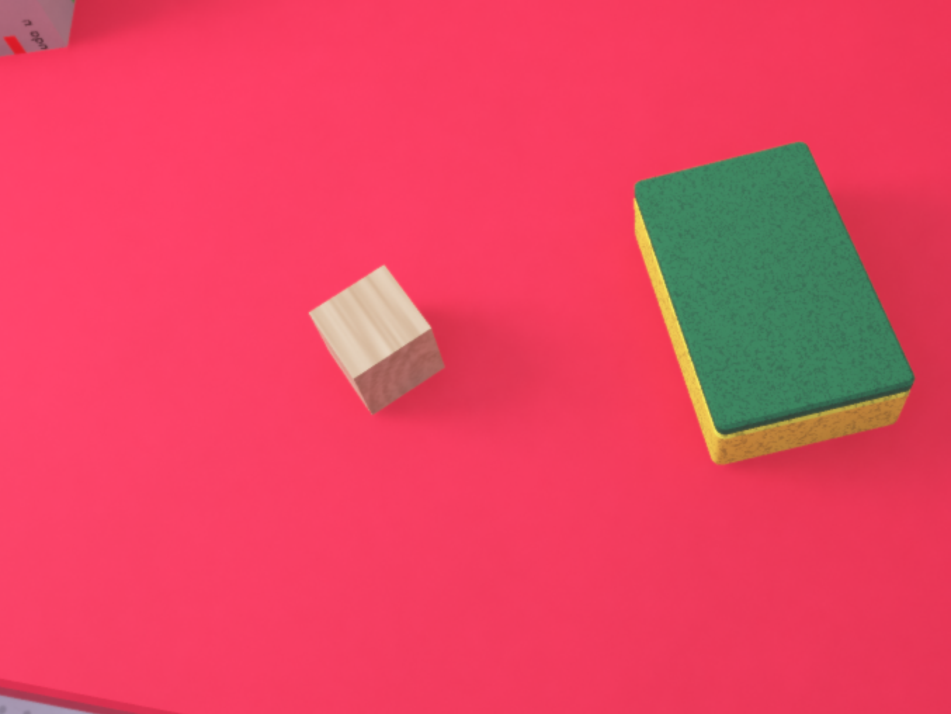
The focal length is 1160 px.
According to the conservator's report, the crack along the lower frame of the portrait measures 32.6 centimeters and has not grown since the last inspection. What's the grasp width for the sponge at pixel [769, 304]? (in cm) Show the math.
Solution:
Distance ≈ 34.4 cm
Opposite edges: (670, 334), (865, 268)
Apparent span = √((865 - 670)² + (334 - 268)²) = 206 px
Actual span = distance × apparent span / focal length = 34.4 × 206 / 1160 = 6.1 cm
